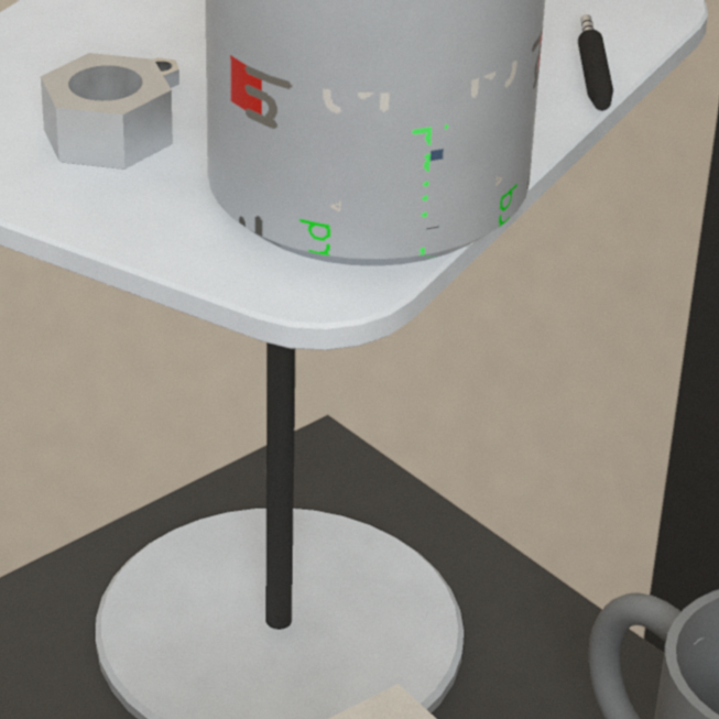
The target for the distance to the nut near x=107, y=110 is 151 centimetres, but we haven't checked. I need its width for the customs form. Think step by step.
Depth ≈ 59.7 cm
Edges: (43, 111), (171, 111)
Apparent size = 171 − 43 = 128 px
Focal length ≈ 2210 px
Physical size = depth × apparent size / focal length = 59.7 × 128 / 2210 = 3.5 cm
